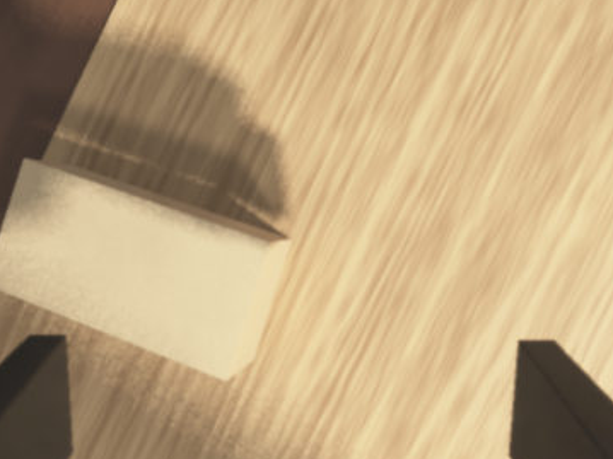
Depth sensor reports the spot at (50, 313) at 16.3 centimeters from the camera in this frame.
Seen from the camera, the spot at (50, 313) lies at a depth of 16.3 centimeters.
